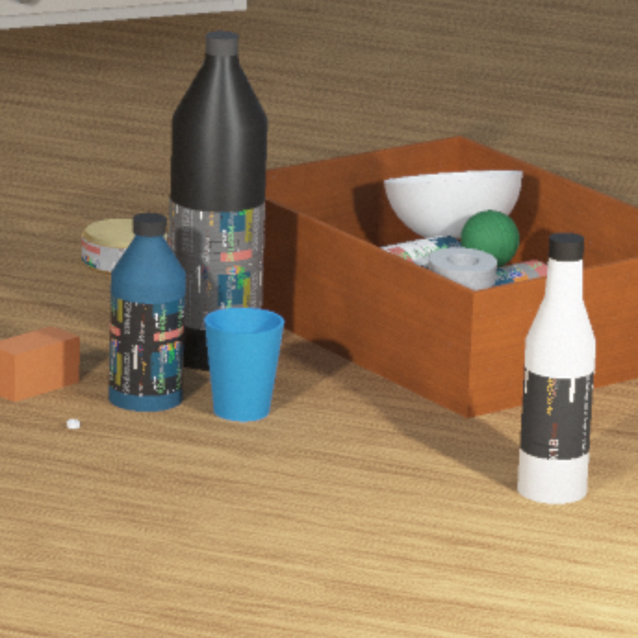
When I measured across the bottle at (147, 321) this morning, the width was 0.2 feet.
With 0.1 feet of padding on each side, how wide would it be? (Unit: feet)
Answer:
0.4
